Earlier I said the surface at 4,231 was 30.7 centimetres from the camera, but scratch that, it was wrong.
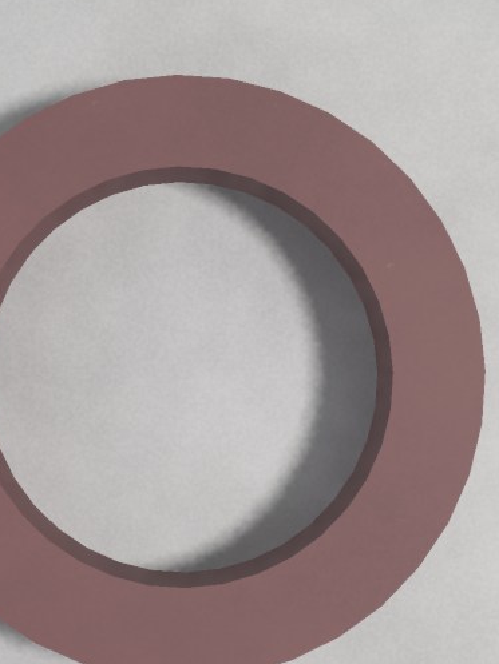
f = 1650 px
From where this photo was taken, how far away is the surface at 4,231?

29.6 centimetres

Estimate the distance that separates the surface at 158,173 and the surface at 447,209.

5.9 centimetres

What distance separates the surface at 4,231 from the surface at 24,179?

1 centimetre

